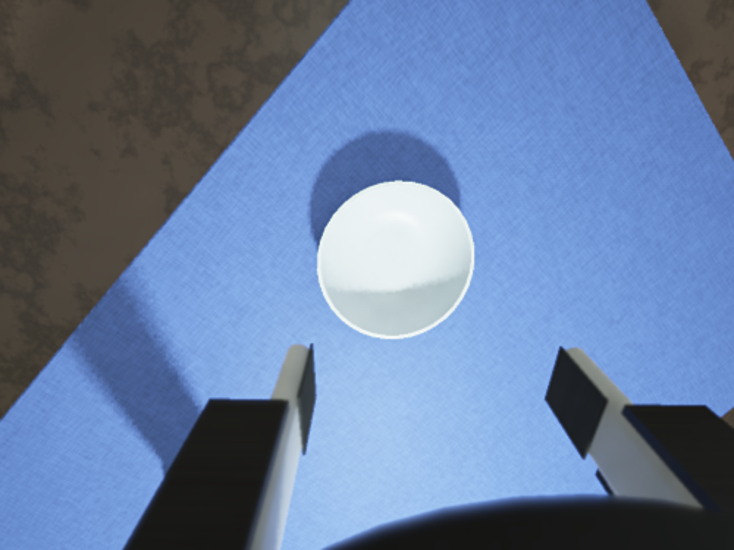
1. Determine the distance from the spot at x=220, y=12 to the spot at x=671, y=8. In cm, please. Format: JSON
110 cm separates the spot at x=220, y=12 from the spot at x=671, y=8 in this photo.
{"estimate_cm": 110}
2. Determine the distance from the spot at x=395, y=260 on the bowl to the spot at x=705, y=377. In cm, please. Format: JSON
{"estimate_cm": 42.6}
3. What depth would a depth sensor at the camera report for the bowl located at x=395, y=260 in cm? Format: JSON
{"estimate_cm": 36.1}
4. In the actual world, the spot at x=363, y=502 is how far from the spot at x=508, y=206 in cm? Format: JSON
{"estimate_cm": 38.2}
